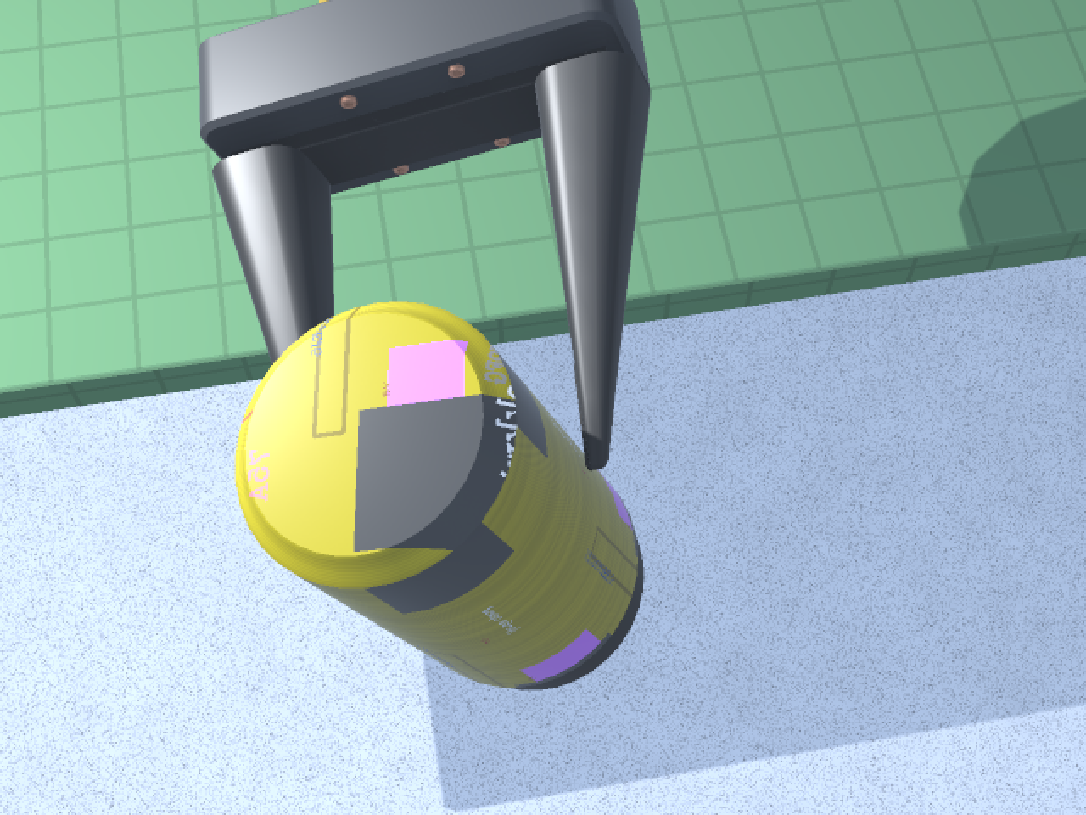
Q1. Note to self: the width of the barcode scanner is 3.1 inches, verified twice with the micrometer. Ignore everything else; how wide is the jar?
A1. 2.8 inches

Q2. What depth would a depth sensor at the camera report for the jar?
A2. 14.4 inches

